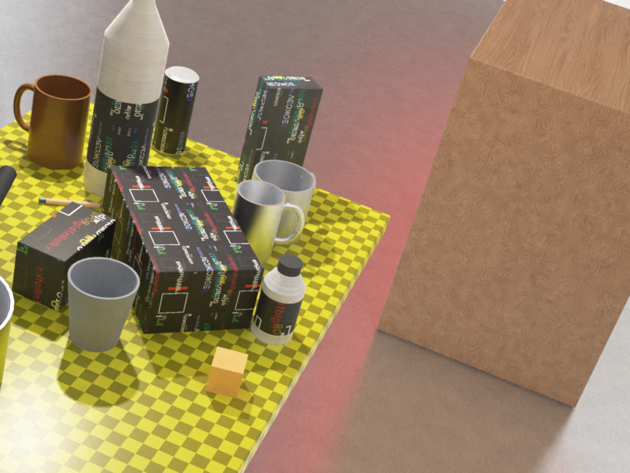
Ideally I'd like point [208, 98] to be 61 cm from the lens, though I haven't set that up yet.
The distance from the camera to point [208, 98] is 372 cm.
